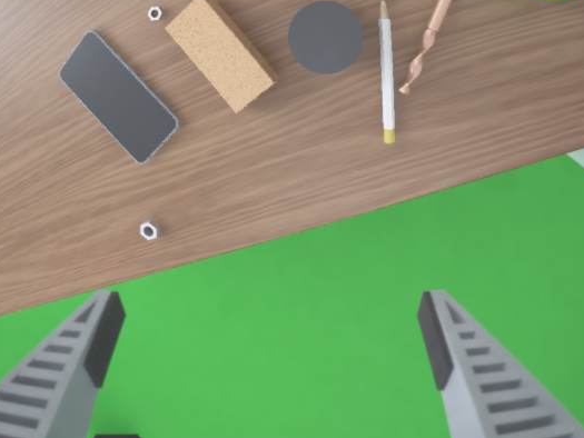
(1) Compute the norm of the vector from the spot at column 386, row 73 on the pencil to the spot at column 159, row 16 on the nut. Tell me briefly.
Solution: Approximately 217mm.
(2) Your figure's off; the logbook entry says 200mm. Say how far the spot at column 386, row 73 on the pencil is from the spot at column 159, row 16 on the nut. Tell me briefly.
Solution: No need to estimate: it's 200mm.
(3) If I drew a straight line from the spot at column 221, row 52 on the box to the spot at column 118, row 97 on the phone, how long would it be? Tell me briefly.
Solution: Straight line: 119mm.
